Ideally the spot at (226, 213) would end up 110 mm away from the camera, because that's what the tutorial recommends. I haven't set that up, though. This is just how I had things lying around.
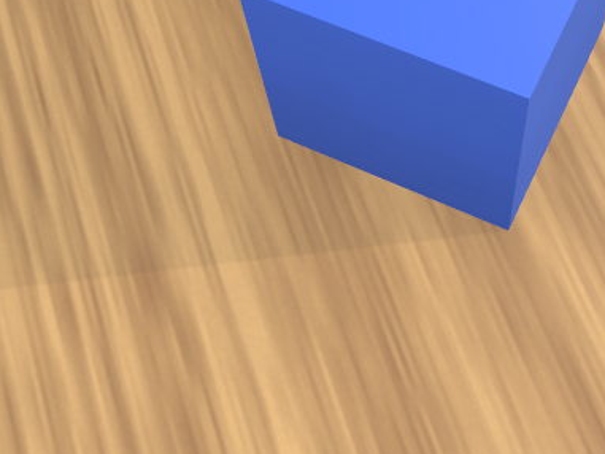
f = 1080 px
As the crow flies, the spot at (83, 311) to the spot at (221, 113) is 35 mm.
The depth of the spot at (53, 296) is 151 mm.
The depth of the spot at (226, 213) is 153 mm.
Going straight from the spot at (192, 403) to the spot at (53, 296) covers 26 mm.
